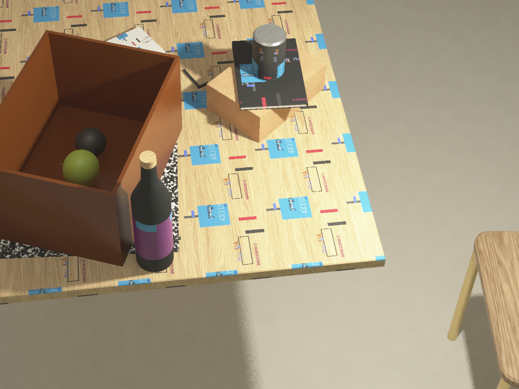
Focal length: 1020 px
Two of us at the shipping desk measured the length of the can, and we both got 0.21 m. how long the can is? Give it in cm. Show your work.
Physical size = 21.0 cm (from the question)
There's nothing to calculate: the length is 21.0 cm.
